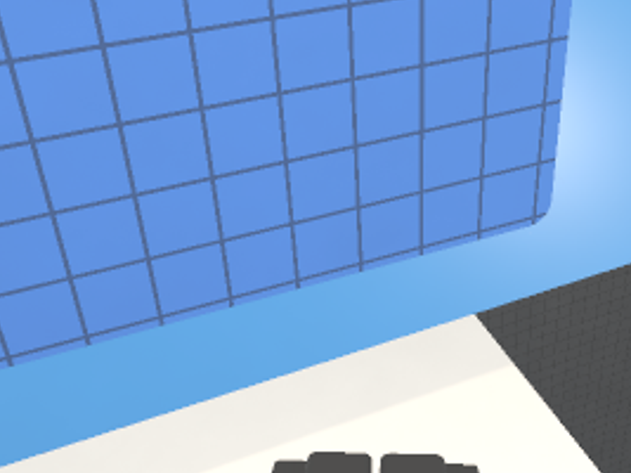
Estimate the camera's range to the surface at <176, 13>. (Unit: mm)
346 mm
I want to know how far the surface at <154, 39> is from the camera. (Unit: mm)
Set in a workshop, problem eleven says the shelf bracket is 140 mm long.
349 mm
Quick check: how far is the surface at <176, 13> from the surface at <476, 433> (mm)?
542 mm
